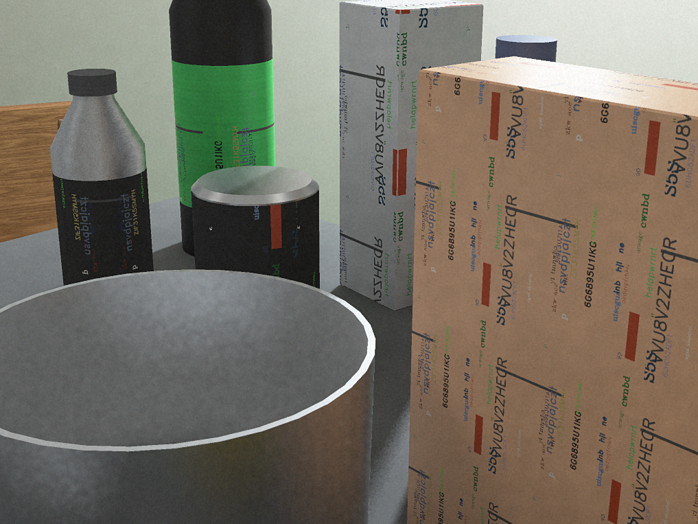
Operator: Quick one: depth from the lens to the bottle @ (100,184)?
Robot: around 64 cm
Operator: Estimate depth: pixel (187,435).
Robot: around 50.8 cm
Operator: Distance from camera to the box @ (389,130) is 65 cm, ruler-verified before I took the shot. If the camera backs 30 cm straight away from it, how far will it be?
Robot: 95 cm
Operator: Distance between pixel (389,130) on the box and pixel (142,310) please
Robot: around 23.4 cm
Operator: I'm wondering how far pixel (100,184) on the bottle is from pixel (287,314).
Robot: around 22.5 cm
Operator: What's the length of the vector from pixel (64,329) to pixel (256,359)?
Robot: around 9.2 cm
